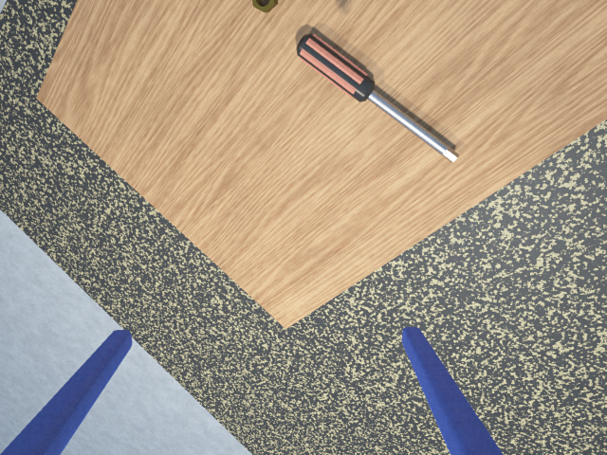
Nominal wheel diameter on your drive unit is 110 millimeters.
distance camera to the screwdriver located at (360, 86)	284 millimeters
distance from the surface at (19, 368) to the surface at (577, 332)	2515 millimeters
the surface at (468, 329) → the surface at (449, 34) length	254 millimeters
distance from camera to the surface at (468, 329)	377 millimeters
